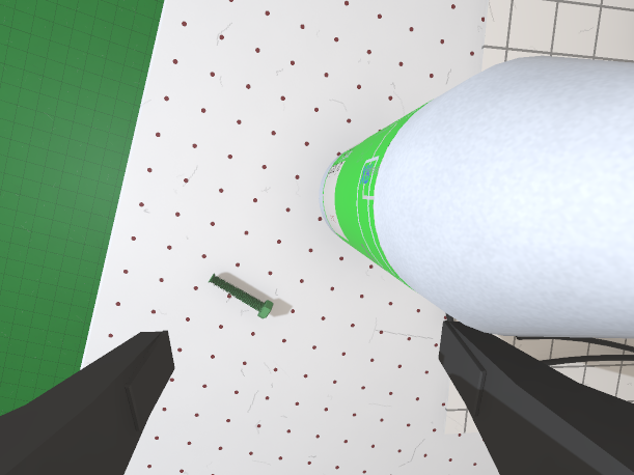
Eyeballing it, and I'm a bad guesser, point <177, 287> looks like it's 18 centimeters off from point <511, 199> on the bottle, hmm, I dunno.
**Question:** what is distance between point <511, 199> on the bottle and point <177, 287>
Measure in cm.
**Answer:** 16.7

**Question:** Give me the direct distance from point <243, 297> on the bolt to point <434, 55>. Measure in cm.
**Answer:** 16.6

